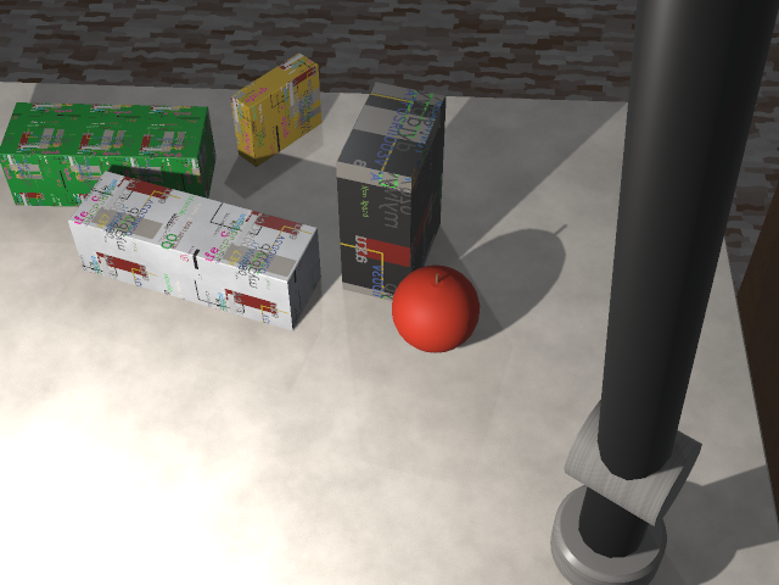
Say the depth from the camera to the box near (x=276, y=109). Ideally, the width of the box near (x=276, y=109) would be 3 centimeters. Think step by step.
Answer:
Actual span ≈ 9.8 cm
Edges: (236, 136), (318, 83)
Span in the image = √((318 - 236)² + (136 - 83)²) = 98 px
Focal length ≈ 1140 px
Depth = focal length · actual span / span in the image = 1140 · 9.8 / 98 = 114.0 cm
